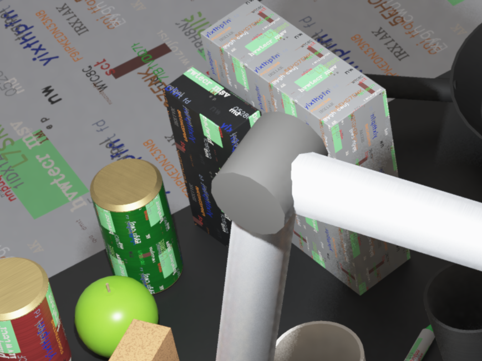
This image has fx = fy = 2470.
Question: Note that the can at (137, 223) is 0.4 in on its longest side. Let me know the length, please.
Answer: I think there's been a mix-up: it looks like 0.4 ft, not 0.4 in.

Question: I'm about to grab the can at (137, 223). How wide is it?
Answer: ~0.2 ft

